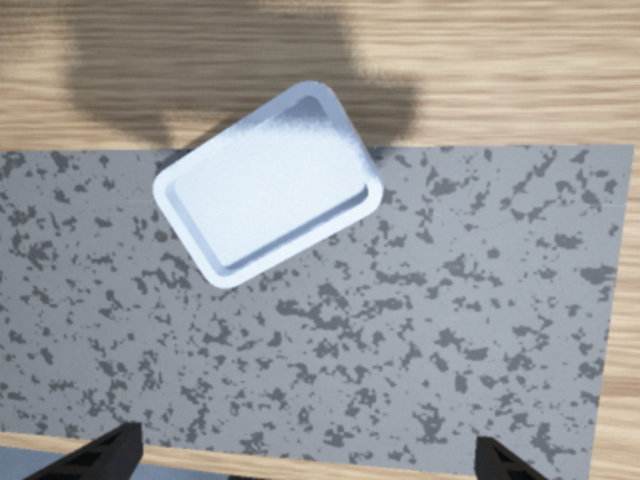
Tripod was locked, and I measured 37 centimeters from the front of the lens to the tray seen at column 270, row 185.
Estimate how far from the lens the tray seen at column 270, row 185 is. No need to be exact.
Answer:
37 centimeters
